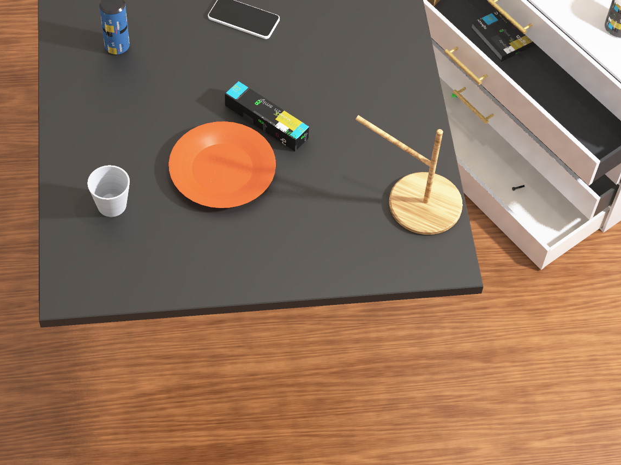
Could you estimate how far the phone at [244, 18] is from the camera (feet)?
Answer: 9.6ft
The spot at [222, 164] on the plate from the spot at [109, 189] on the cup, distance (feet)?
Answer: 0.8ft
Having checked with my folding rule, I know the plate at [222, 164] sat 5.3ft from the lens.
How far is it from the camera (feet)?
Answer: 5.3ft
